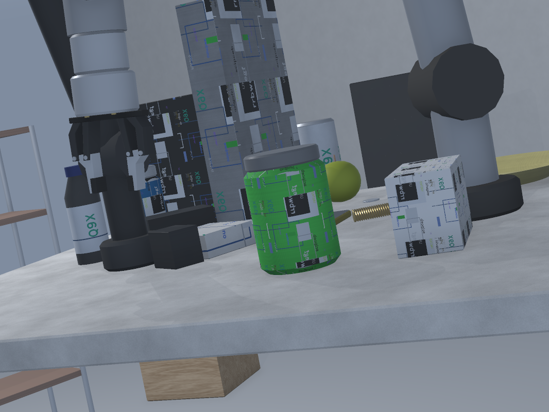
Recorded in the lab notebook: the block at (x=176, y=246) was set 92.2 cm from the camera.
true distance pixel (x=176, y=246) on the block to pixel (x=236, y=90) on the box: 23.1 cm.
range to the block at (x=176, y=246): 92.2 cm.
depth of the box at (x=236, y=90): 108 cm.
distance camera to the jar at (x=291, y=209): 77.4 cm.
